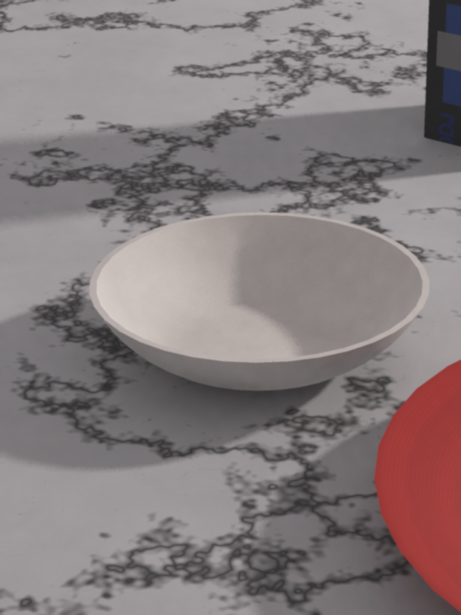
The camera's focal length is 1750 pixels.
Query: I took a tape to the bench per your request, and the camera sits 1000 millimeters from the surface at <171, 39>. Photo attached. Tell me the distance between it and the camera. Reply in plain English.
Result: That's given as 1000 millimeters.
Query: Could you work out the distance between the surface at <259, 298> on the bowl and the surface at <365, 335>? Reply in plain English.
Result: 54 millimeters
